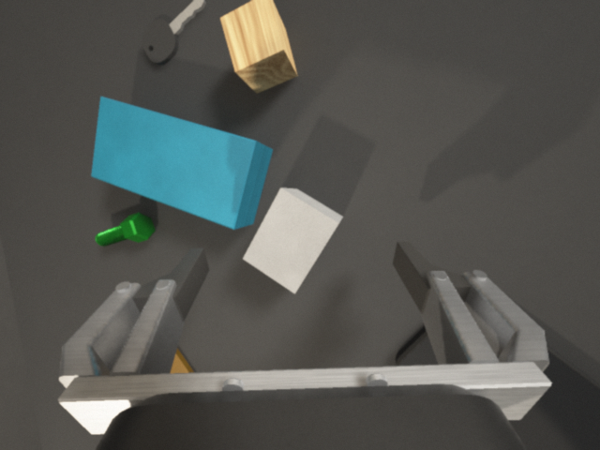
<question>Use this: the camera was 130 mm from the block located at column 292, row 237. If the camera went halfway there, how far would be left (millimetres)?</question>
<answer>65</answer>
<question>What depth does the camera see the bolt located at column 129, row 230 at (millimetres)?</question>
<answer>176</answer>
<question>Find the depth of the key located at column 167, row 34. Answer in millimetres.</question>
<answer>166</answer>
